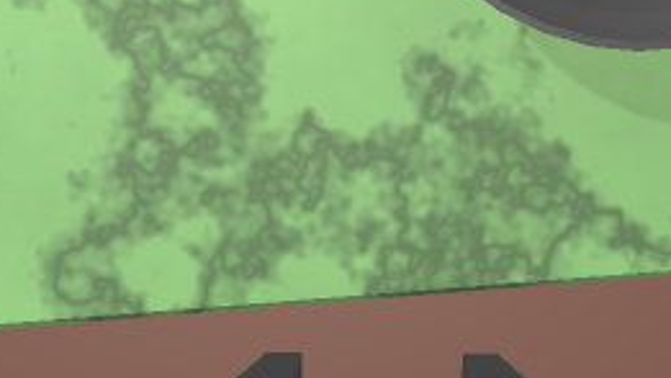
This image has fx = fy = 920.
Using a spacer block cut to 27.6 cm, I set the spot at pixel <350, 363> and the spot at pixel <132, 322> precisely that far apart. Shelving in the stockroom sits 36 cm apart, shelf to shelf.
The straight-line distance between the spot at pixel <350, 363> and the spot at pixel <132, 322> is 27.6 cm.
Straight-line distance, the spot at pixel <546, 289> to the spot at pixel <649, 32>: 94.8 cm.
